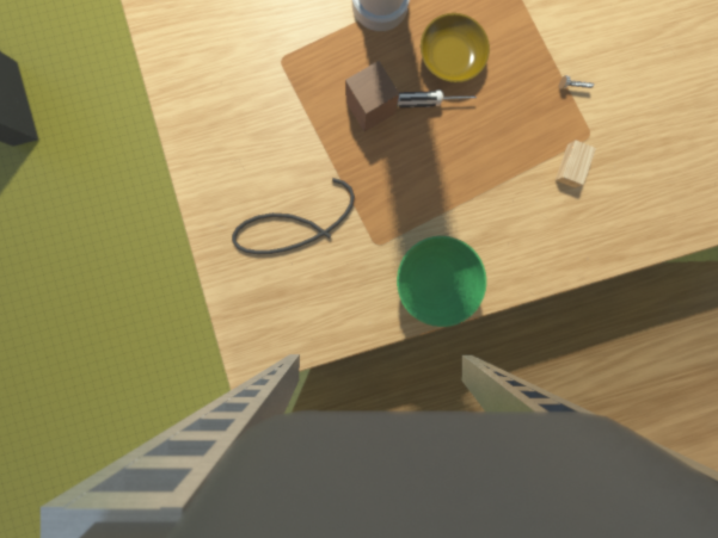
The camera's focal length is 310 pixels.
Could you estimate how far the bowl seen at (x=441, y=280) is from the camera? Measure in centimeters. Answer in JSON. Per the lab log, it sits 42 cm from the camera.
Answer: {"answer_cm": 42}
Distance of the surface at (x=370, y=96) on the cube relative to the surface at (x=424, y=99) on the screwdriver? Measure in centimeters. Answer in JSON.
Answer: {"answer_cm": 8.2}
